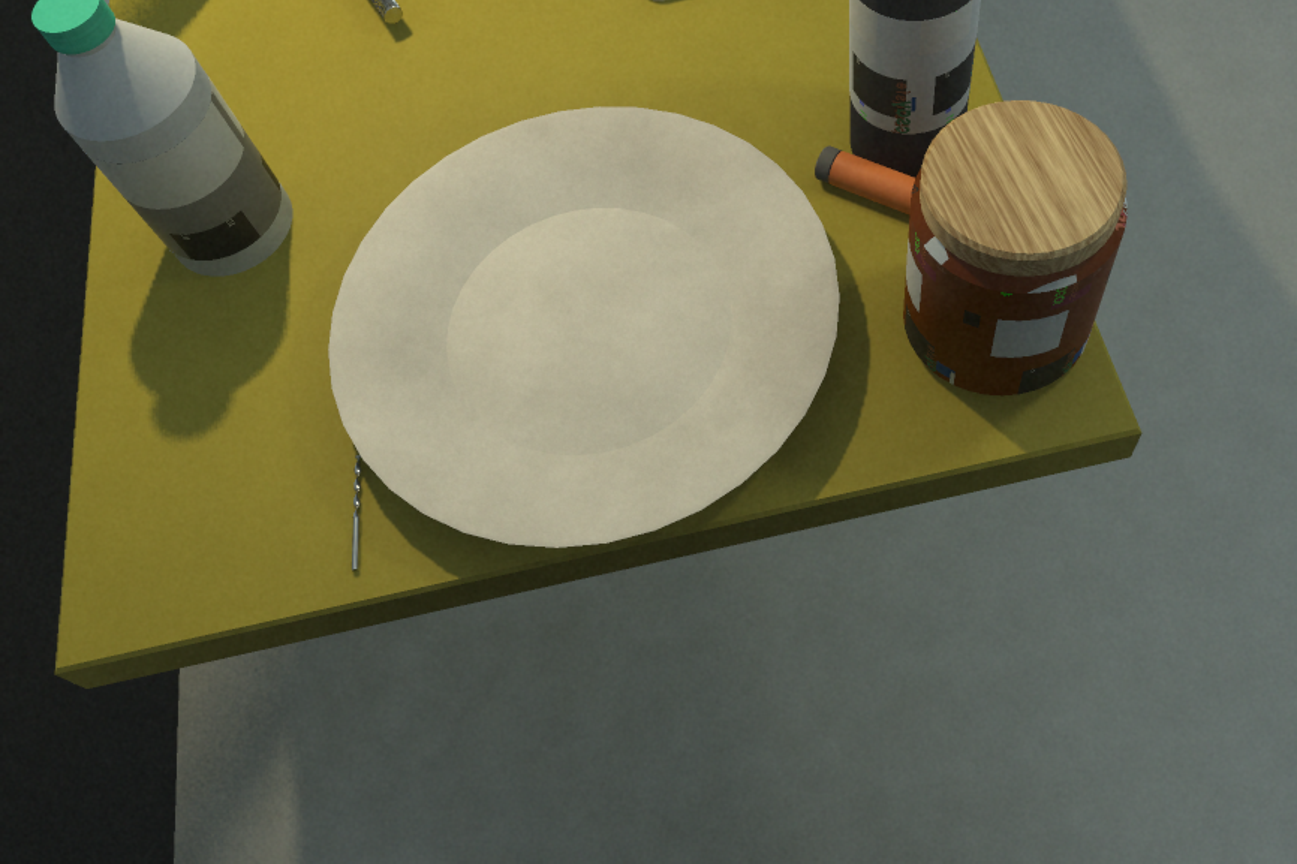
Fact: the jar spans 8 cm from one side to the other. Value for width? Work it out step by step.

Real span ≈ 8.0 cm (given)
Answer: 8.0 cm
